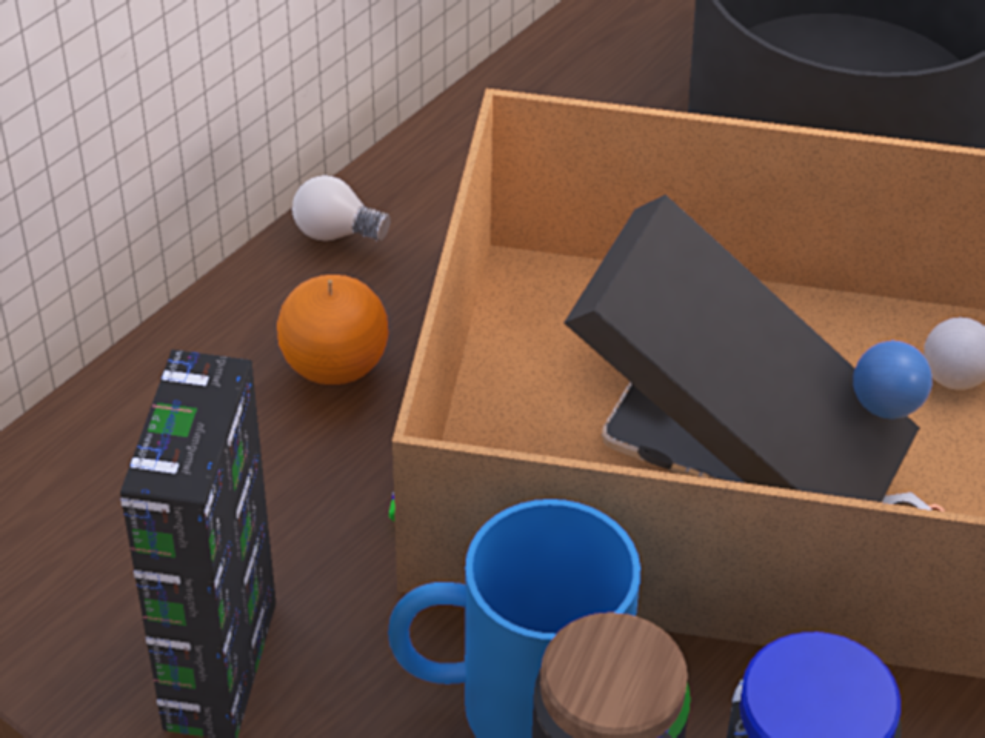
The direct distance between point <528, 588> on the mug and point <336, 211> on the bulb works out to 30.3 cm.
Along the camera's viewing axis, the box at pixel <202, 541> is 95.8 cm out.
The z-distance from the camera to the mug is 108.3 cm.
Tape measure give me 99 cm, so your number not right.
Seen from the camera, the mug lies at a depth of 99 cm.
